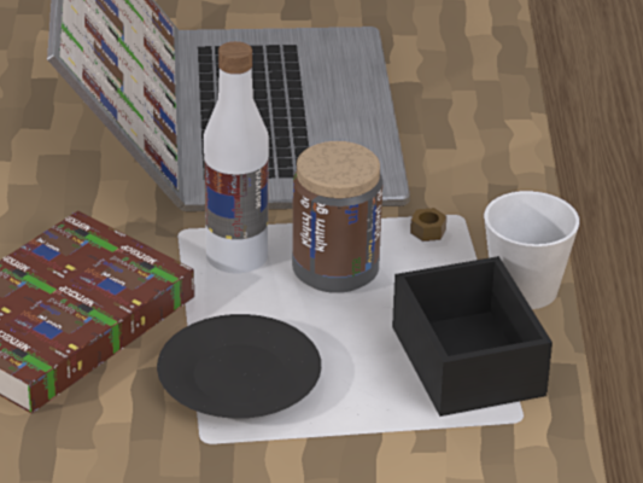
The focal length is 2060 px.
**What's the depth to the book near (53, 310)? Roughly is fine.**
6ft

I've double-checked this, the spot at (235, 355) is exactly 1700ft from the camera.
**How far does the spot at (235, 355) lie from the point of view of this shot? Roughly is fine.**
That 1700ft doesn't fit this picture. I'd estimate 6ft.

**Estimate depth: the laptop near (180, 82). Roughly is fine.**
7ft

